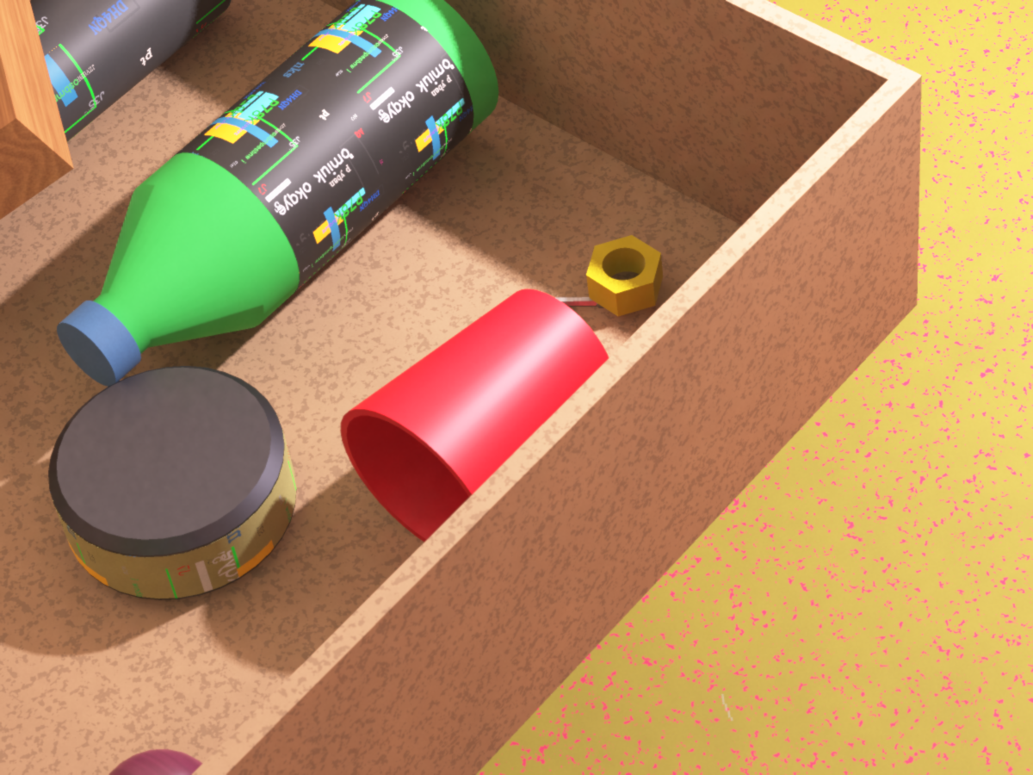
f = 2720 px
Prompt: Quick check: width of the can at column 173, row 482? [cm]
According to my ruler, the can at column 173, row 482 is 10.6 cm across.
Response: 10.6 cm.

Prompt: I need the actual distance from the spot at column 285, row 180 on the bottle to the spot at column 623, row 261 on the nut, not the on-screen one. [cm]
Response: 17 cm.

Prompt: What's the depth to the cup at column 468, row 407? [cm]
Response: 118.3 cm.

